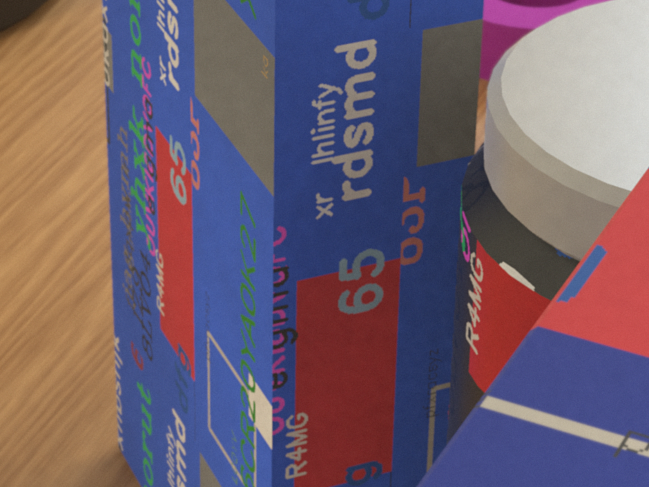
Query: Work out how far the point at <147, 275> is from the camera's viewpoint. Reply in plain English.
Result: The point at <147, 275> sits about 48 centimeters away.
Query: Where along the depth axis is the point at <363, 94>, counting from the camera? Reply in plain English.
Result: The point at <363, 94> sits about 39.3 centimeters away.
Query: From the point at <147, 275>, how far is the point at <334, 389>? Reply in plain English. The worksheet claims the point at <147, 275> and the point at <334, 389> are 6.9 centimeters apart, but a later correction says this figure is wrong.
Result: Approximately 7 centimeters.
